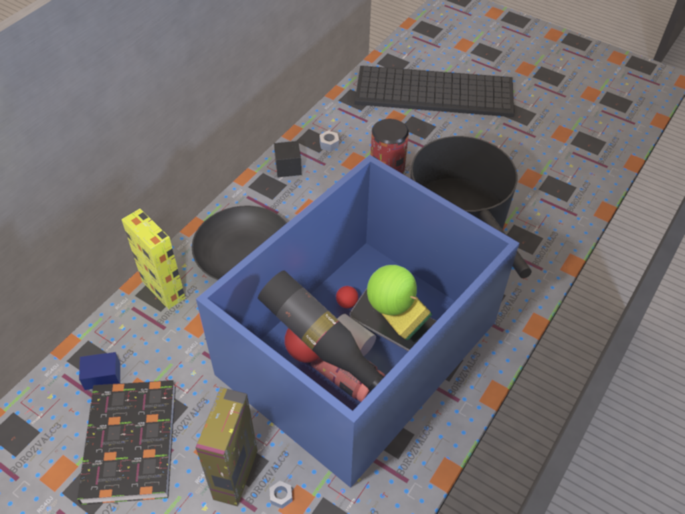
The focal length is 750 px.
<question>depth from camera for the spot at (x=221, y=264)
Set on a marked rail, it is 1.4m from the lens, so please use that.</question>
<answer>1.4m</answer>
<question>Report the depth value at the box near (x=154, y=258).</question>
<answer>Around 1.22m</answer>
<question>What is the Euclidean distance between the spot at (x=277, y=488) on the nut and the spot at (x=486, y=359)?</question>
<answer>Around 0.42m</answer>
